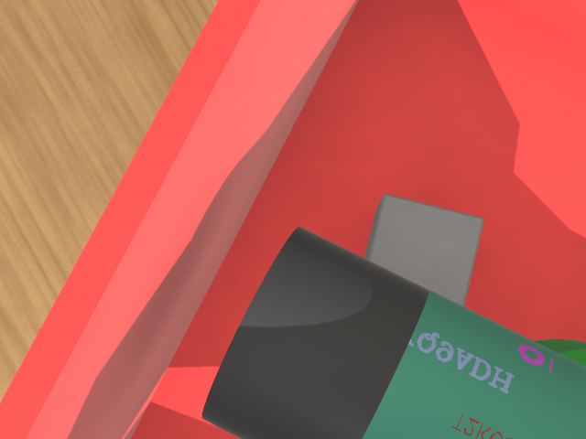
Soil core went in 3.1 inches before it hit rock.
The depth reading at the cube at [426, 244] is 13.5 inches.
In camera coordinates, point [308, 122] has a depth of 15.1 inches.
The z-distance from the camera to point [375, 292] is 10.4 inches.
